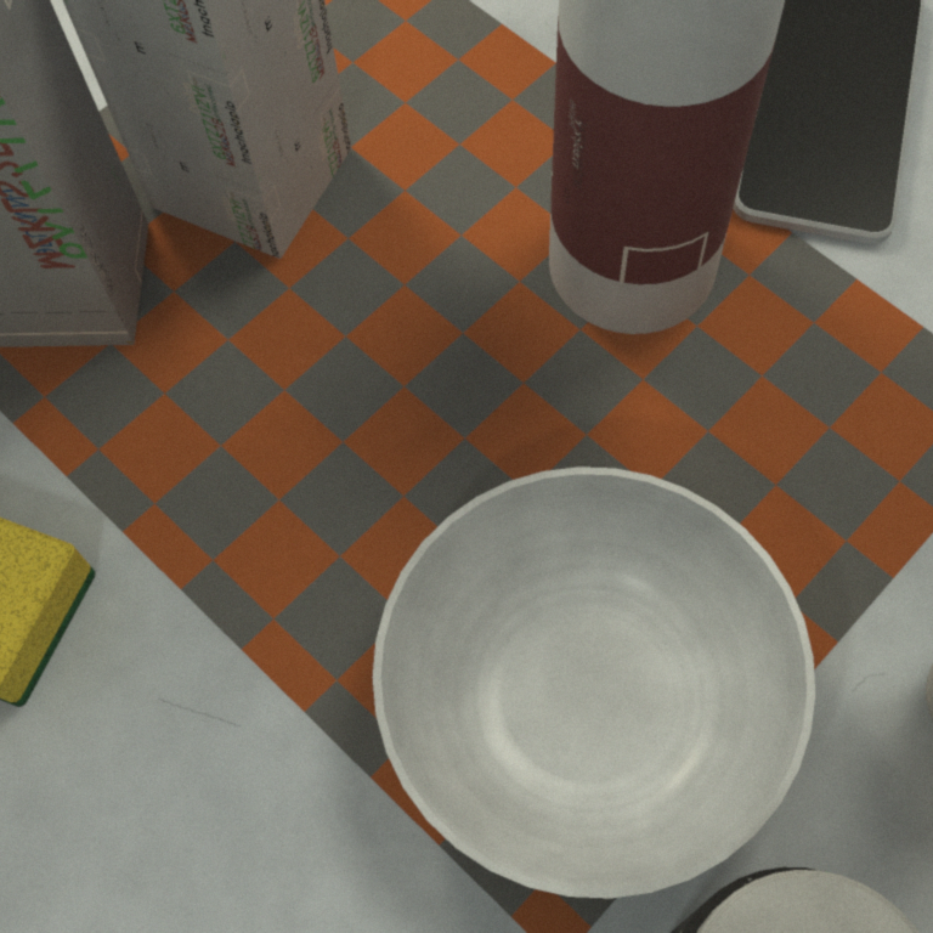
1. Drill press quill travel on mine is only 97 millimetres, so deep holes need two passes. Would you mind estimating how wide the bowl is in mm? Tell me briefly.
Somewhere near 157 mm.
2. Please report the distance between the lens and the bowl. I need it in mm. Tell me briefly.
The depth is 504 mm.
